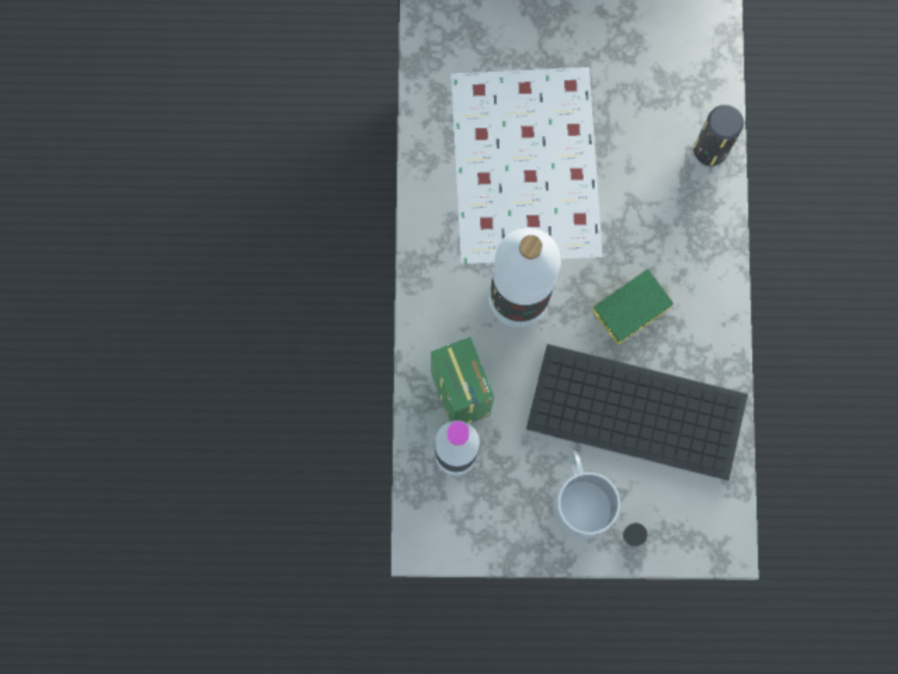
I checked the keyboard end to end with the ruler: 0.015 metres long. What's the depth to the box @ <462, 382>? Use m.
2.2 metres, roughly.
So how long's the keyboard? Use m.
About 0.3 metres, going by the photo. Is 0.015 metres a typo?
